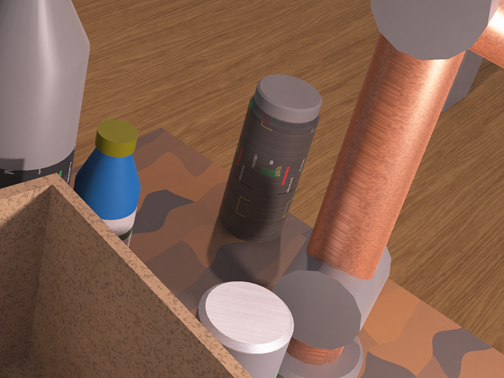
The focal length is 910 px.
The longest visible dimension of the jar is 16 centimeters.
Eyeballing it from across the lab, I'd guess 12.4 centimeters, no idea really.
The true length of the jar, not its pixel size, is 16 centimeters.
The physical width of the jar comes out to 6.2 centimeters.
